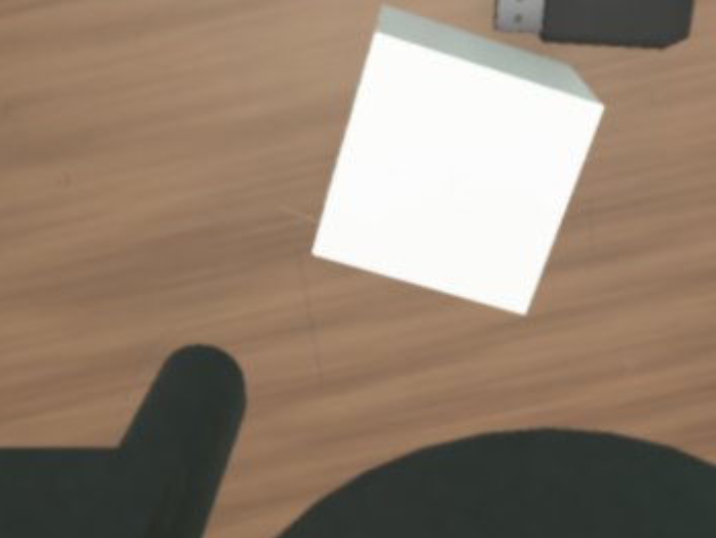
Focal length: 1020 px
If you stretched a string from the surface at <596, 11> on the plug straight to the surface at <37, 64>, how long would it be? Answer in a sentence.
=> It comes to 14.3 cm.
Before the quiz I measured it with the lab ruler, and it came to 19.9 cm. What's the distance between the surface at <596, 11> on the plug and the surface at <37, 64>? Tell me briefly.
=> Straight line: 19.9 cm.
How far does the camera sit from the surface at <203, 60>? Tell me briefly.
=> 37.8 cm from the camera.
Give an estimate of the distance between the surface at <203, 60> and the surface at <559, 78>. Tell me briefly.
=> 13 cm
